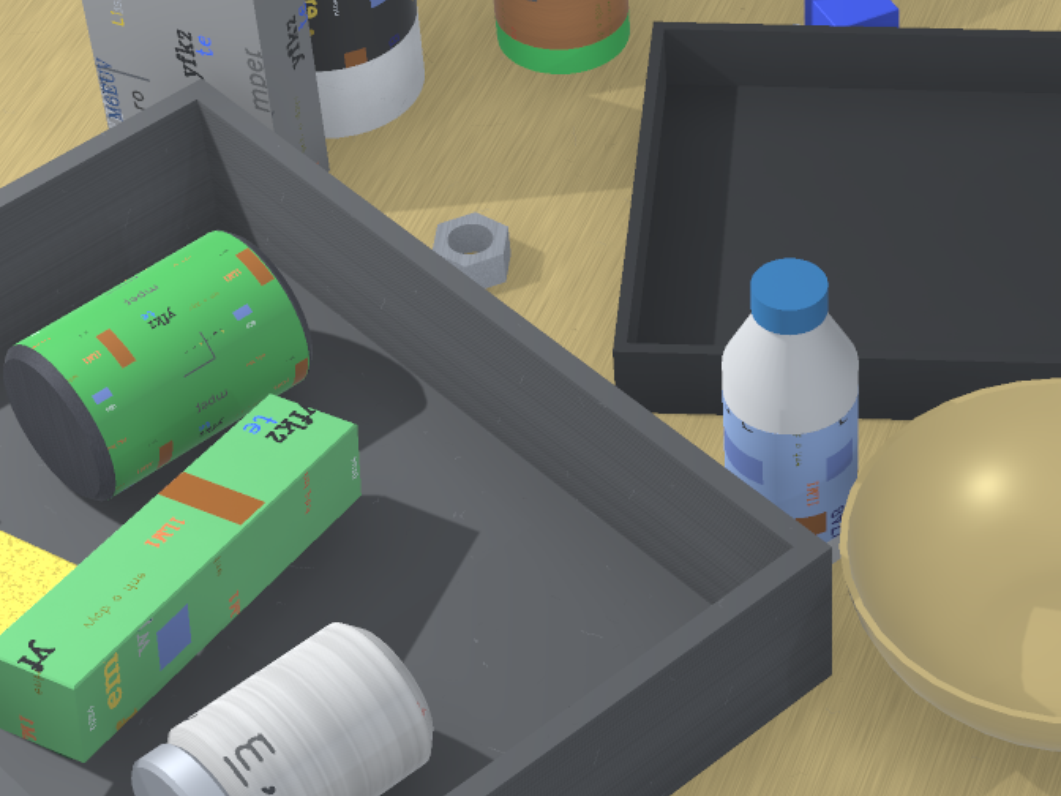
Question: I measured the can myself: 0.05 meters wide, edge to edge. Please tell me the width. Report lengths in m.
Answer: 0.05 meters.

